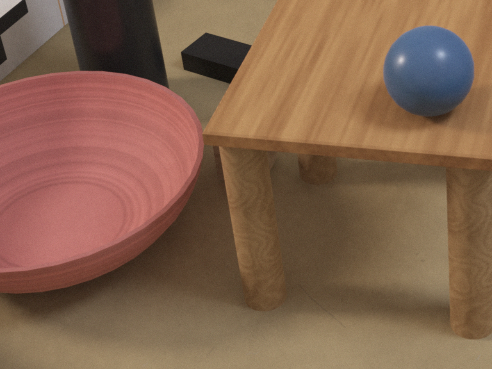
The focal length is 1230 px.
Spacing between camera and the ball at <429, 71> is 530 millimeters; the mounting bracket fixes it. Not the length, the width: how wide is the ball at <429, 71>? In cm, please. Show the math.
Distance from the camera = 53.0 cm (given)
Edges: (383, 70), (474, 70)
Size in pixels = 474 − 383 = 91 px
True size = distance from the camera × size in pixels ÷ focal length = 53.0 × 91 ÷ 1230 = 3.9 cm
